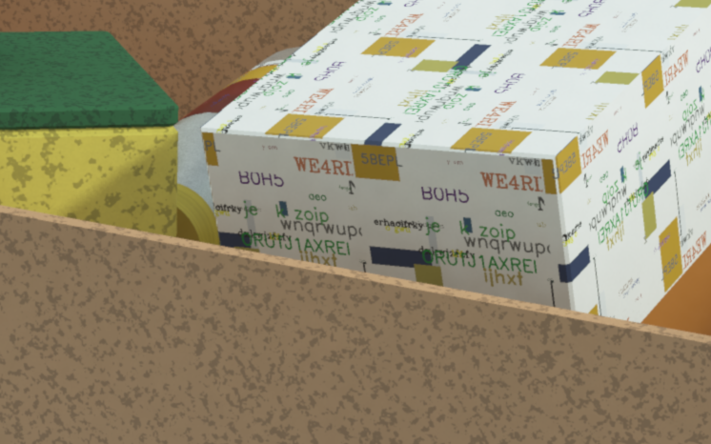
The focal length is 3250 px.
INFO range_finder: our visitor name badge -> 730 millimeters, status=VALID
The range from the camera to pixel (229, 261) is 766 millimeters.
